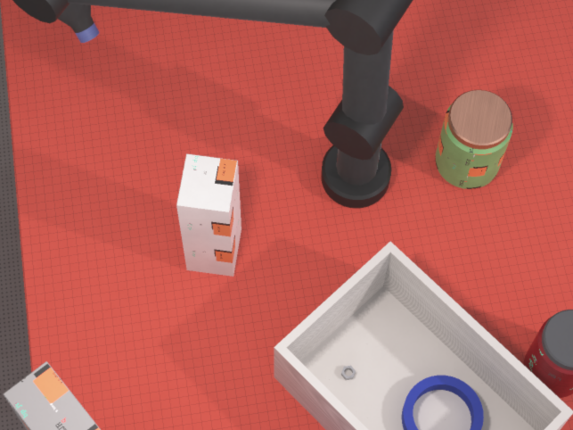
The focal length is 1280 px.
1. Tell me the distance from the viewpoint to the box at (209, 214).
1.53 m
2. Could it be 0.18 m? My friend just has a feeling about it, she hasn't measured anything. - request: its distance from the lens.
1.53 m
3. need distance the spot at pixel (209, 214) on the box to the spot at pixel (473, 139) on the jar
0.36 m
